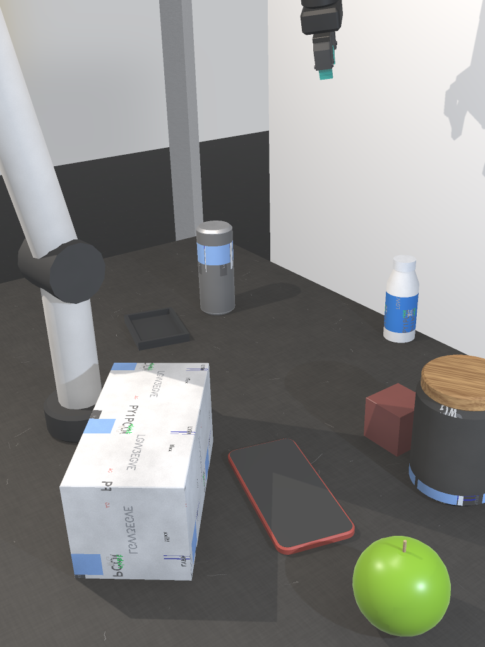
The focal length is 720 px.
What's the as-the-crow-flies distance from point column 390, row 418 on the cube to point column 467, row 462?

110 mm.

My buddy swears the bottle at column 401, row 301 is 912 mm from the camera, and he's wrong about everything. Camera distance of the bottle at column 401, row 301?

967 mm.

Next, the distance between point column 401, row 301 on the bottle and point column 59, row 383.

459 mm.

